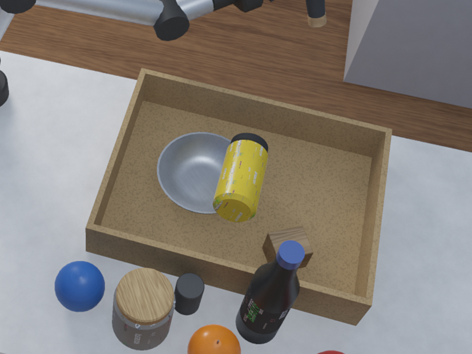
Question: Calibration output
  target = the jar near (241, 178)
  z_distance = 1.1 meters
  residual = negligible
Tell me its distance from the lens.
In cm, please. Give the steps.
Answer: Depth = 110.0 cm (from the question)
Answer: 110.0 cm
